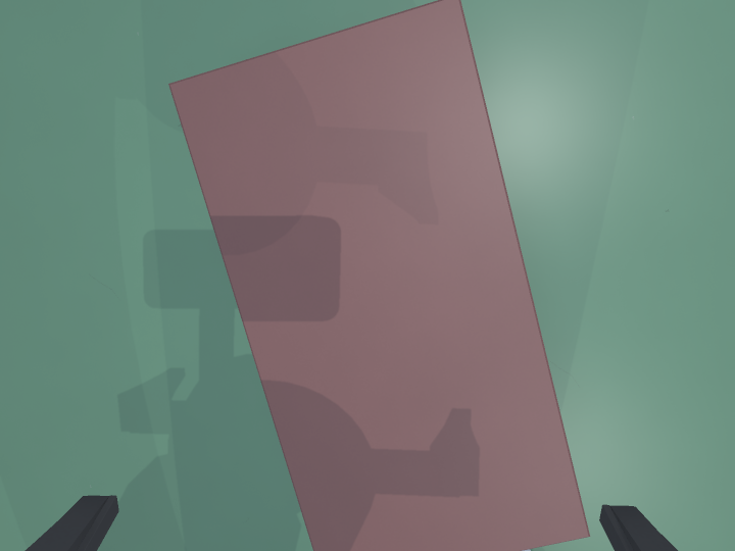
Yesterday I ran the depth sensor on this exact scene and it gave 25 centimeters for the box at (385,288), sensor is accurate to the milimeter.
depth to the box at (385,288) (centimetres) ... 25
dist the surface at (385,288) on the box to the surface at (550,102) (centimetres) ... 17
